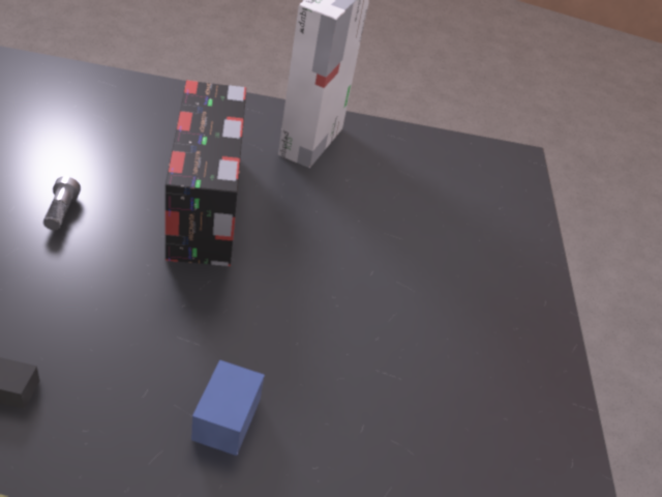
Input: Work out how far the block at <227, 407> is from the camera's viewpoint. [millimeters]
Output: 527 mm.
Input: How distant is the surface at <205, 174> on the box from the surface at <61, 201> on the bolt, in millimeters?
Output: 153 mm.
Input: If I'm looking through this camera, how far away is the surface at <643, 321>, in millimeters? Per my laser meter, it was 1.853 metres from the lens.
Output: 1853 mm.
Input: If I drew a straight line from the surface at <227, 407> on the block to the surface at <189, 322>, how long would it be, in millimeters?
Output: 111 mm.
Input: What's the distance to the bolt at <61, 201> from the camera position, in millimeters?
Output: 648 mm.
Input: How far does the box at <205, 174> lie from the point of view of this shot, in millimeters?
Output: 596 mm.
